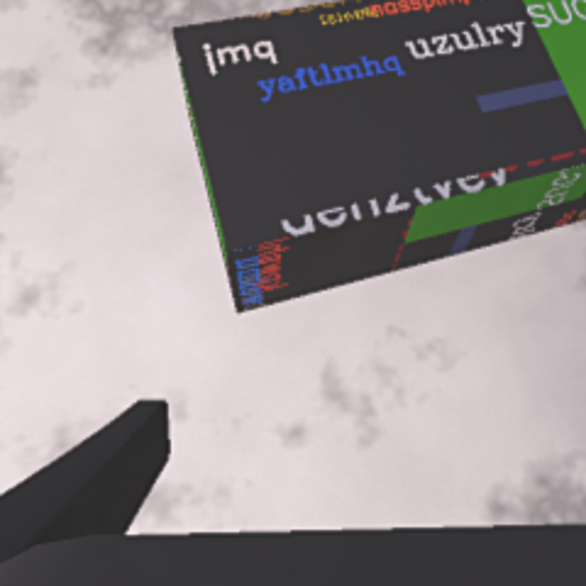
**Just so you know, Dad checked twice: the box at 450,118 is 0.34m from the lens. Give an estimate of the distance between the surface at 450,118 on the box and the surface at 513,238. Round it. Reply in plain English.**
It comes to 0.1m.

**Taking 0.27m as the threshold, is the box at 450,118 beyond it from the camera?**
yes

